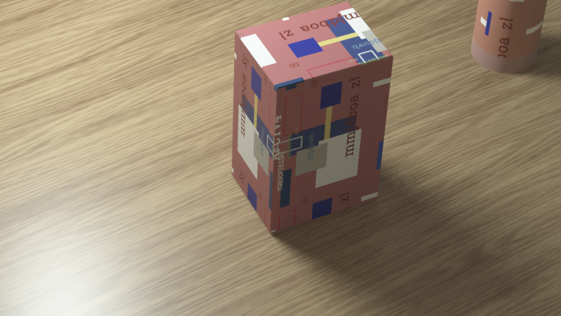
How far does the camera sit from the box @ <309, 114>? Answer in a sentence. That's 0.945 metres.
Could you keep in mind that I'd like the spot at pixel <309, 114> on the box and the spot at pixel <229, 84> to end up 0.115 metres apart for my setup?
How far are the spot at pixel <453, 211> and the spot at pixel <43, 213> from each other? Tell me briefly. Roughly 0.276 metres.
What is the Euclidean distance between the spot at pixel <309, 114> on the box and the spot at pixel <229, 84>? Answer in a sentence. That's roughly 0.18 metres.
